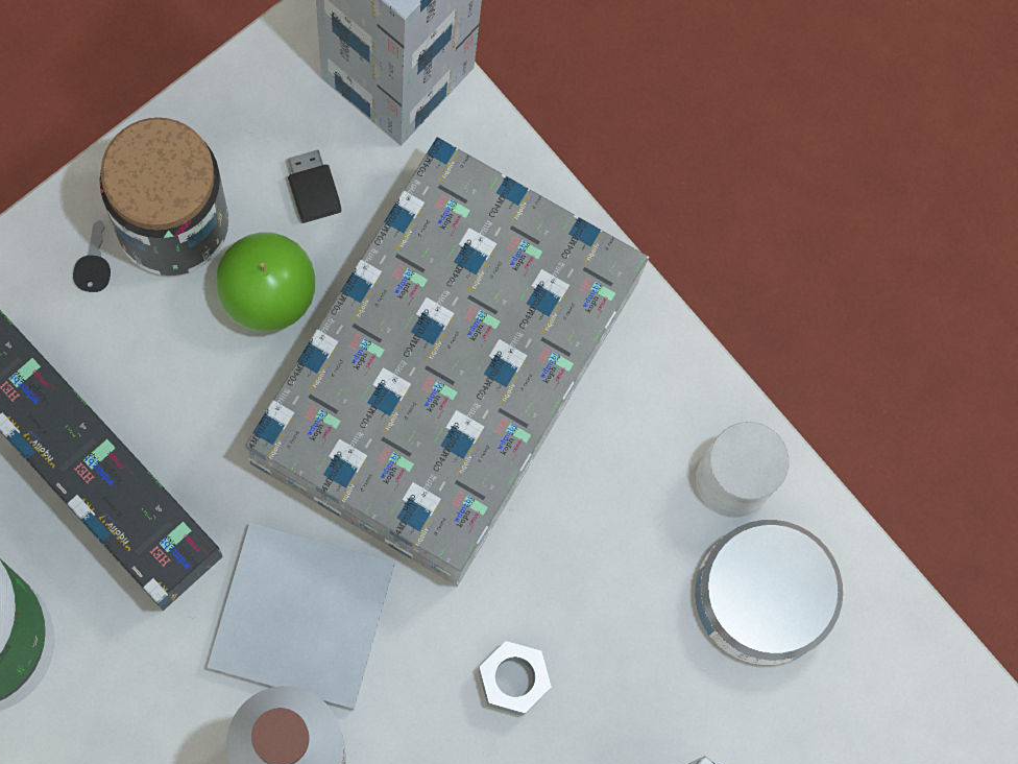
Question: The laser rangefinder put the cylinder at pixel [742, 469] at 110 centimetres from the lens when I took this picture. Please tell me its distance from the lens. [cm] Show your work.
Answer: Depth = 110.0 cm (your figure)
There's nothing to calculate: the depth is 110.0 cm.
